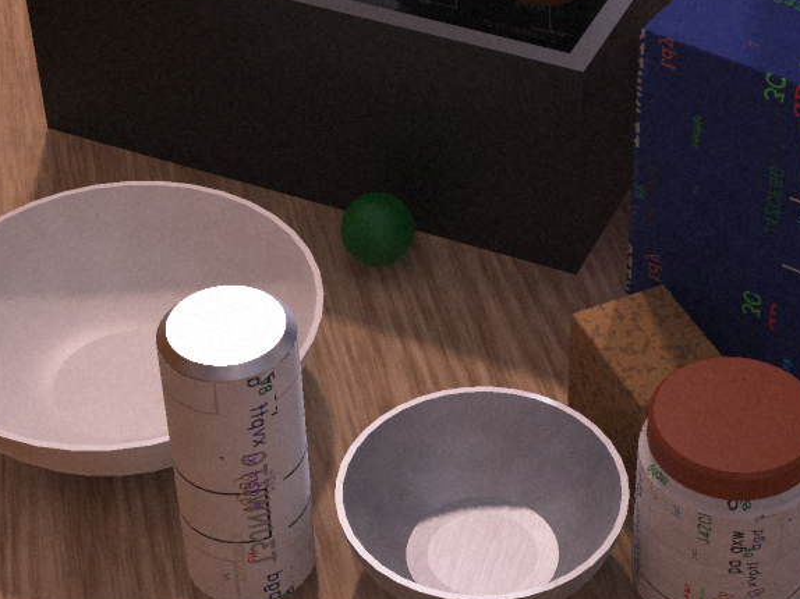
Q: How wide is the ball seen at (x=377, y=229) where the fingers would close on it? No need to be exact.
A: Approx. 4 cm.
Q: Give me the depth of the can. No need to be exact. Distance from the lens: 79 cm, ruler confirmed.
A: 79 cm.
